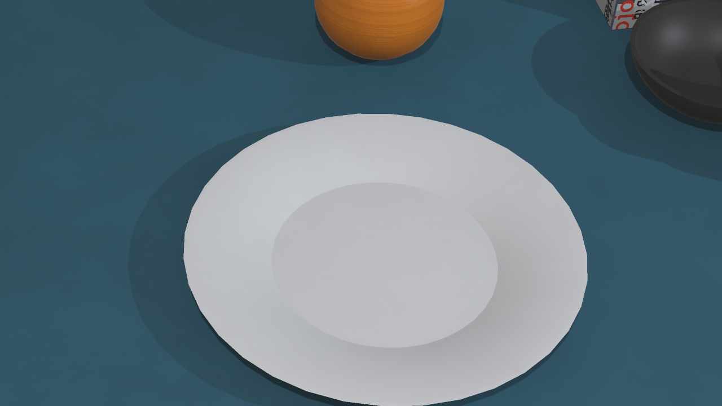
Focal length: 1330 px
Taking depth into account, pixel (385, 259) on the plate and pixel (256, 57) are 17.9 cm apart.
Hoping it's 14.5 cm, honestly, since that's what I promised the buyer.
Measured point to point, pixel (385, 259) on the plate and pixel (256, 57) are 17.9 cm apart.
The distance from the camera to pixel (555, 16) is 82.6 cm.
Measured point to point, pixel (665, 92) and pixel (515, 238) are 13.4 cm apart.
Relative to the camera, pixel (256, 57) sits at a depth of 78.1 cm.
